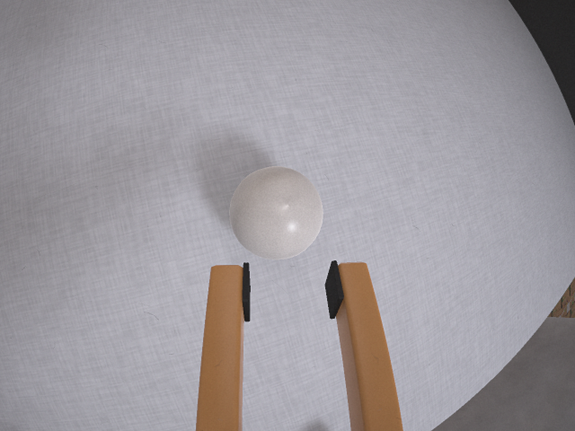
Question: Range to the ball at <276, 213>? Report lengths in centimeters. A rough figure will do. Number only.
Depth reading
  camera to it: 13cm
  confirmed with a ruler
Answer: 13

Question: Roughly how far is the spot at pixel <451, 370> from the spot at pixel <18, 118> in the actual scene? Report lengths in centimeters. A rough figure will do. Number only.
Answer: 39

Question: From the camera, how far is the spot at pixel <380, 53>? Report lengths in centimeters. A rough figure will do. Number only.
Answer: 23

